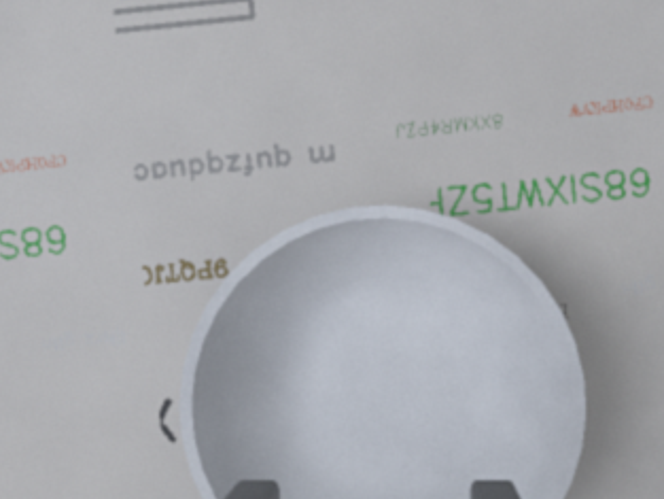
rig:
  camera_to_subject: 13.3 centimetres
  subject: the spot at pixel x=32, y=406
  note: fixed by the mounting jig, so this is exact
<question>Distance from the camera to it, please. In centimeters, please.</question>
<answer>13.3 centimetres</answer>
